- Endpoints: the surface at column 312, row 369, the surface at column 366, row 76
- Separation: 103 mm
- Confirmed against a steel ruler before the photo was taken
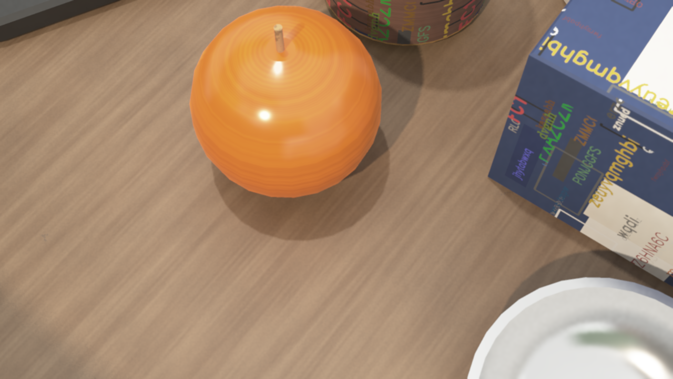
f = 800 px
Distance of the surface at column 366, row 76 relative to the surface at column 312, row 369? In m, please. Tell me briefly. Using the given value, 0.103 m.
